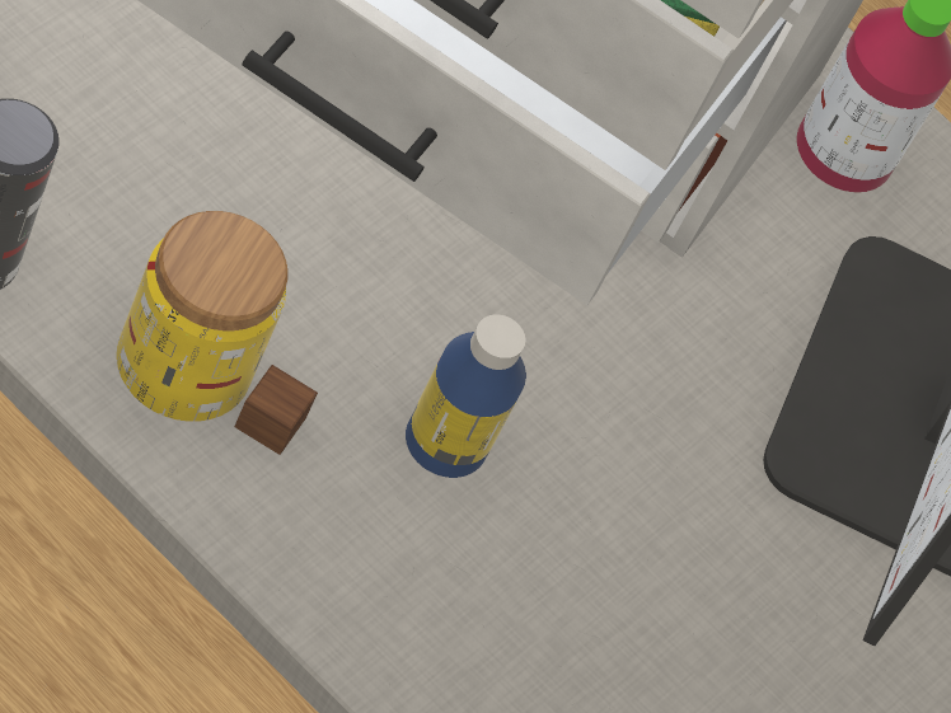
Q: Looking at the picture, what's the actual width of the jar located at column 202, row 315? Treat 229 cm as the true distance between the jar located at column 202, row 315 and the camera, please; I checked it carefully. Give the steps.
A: Distance = 229.0 cm (from the question)
Endpoints: (139, 288), (267, 343)
Apparent size = √((267 - 139)² + (343 - 288)²) = 139 px
Focal length ≈ 3970 px
True size = distance · apparent size / focal length = 229.0 · 139 / 3970 = 8.0 cm
